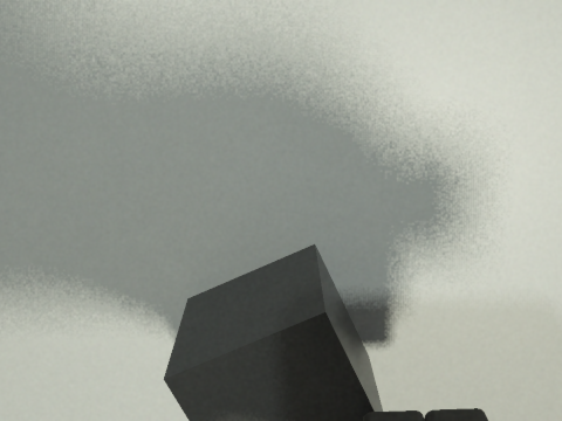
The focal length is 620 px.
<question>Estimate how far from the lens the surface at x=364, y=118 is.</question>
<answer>Around 12.7 centimeters</answer>
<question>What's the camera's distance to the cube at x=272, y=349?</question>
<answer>Around 10.9 centimeters</answer>
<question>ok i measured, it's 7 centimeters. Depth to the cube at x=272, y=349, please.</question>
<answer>7 centimeters</answer>
